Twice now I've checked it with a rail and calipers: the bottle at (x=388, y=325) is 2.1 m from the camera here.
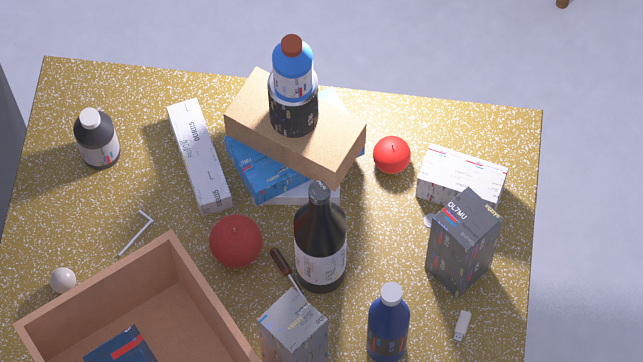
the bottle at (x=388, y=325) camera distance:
2.1 m
